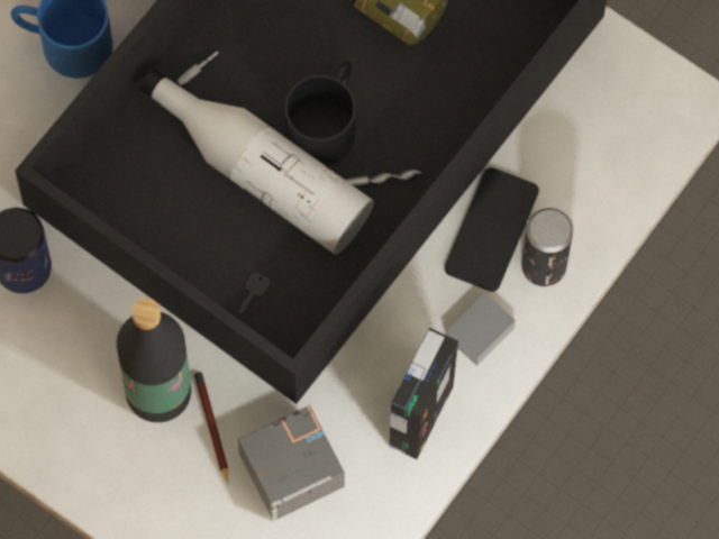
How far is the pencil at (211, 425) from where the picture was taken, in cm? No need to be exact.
429
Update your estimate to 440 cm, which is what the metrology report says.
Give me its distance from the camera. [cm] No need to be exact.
440
